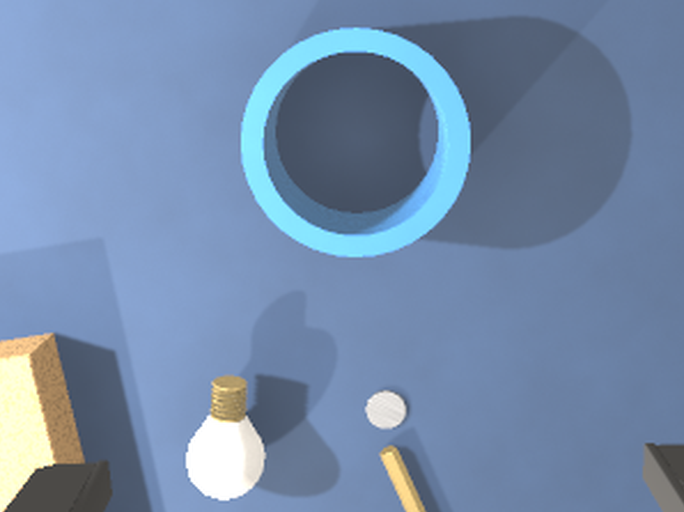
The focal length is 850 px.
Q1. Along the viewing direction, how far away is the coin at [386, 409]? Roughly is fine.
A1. About 0.42 meters.

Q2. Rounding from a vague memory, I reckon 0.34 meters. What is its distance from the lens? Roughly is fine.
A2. About 0.42 meters.

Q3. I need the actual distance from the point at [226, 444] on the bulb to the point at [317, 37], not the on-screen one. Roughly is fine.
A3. About 0.19 meters.

